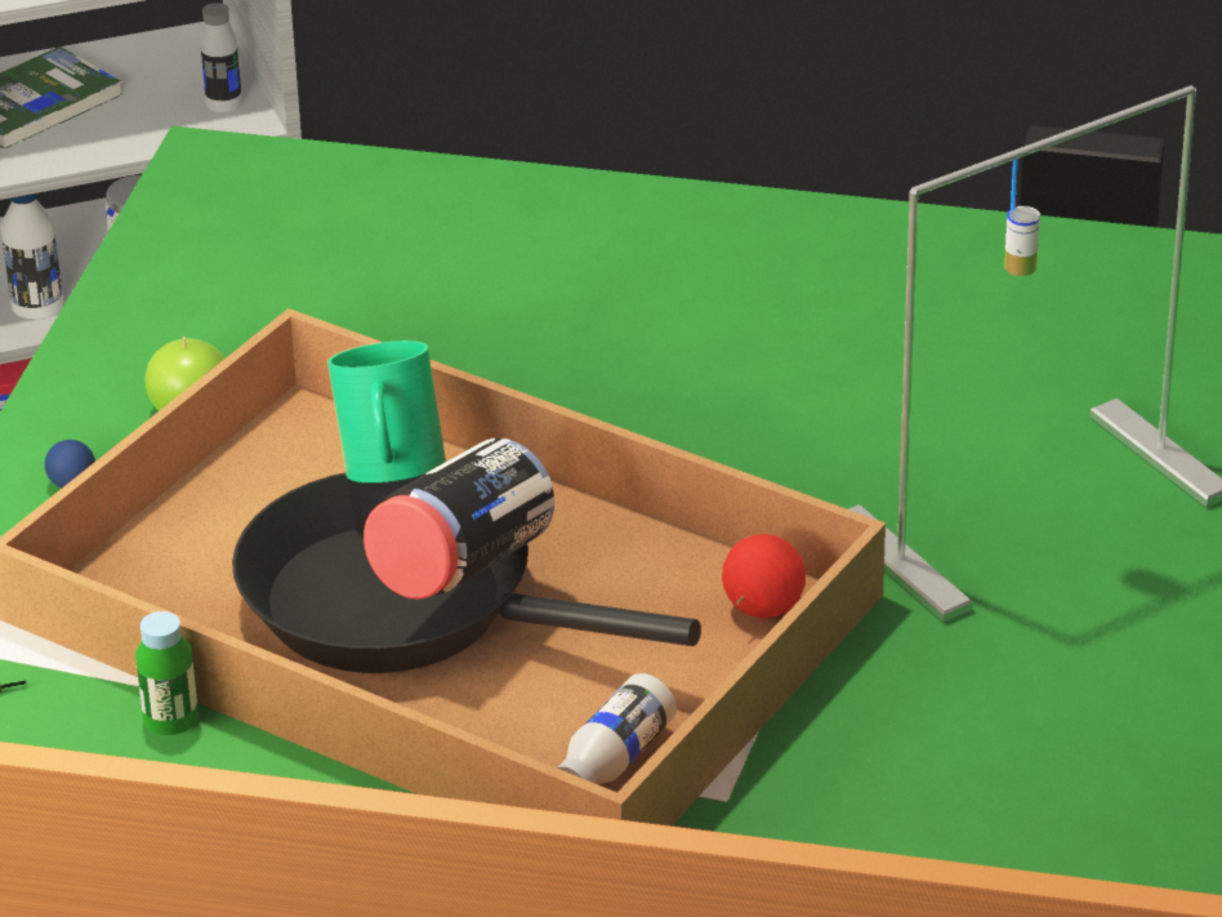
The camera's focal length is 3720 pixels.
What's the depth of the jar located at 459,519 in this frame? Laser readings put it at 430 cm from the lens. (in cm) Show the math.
Depth = 430.0 cm (from the question)
There's nothing to calculate: the depth is 430.0 cm.
